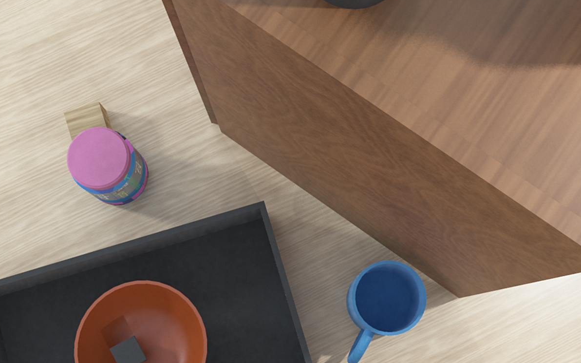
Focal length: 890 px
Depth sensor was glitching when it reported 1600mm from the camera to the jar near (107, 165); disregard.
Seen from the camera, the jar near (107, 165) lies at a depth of 834mm.
